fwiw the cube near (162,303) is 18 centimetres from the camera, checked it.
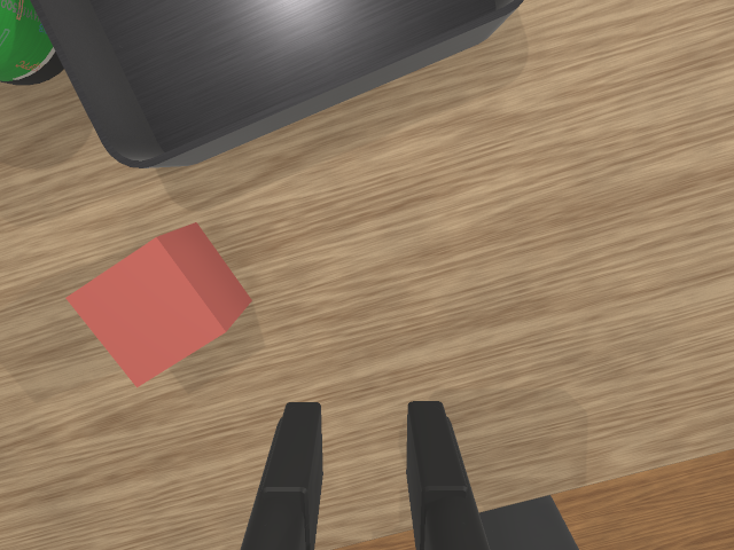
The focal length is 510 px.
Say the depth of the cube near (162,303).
18 centimetres.
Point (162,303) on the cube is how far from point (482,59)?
15.2 centimetres.
